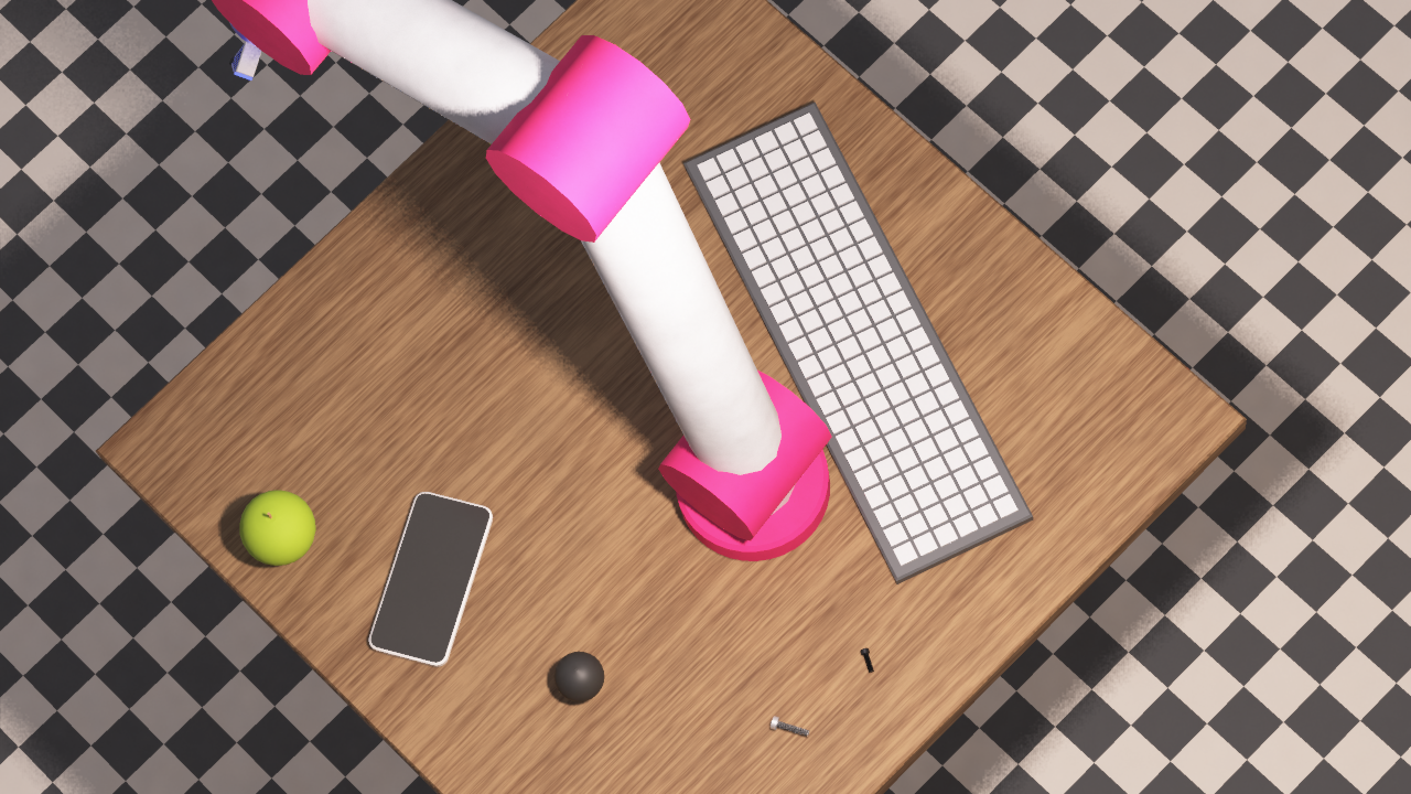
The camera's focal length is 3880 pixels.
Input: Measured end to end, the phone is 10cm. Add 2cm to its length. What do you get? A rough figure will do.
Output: 12cm
